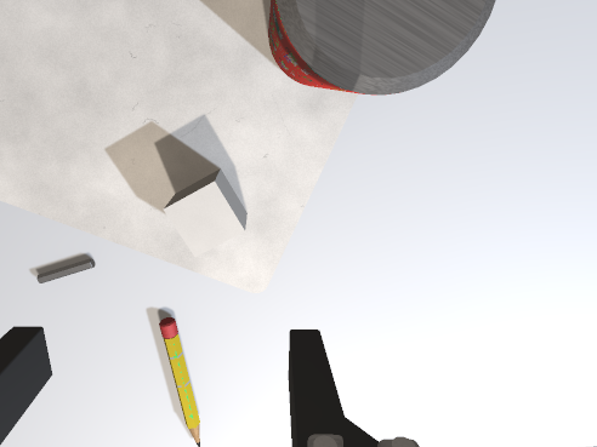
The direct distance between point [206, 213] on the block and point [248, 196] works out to 4 cm.
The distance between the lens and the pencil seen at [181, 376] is 27 cm.
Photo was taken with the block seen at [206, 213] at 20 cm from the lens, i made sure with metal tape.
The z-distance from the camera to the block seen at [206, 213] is 20 cm.
